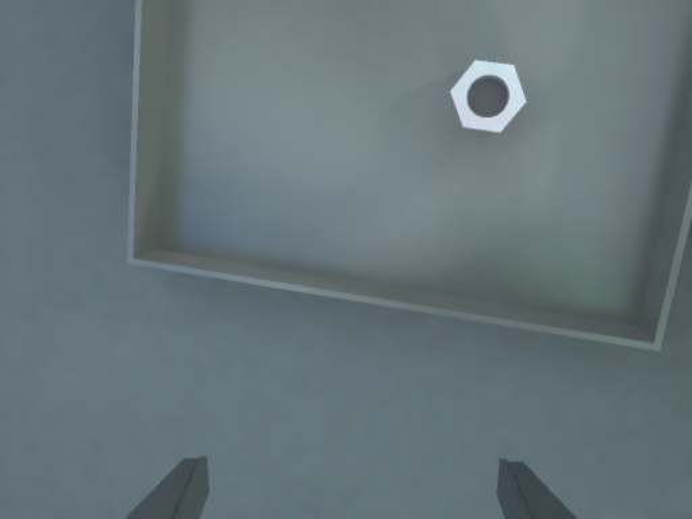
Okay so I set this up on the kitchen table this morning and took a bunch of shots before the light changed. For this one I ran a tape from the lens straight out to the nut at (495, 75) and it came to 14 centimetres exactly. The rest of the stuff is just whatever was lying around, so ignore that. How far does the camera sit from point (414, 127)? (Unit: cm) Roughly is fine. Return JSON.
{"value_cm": 15}
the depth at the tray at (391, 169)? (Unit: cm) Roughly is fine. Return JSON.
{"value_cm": 16}
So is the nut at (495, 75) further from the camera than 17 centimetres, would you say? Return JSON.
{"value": false}
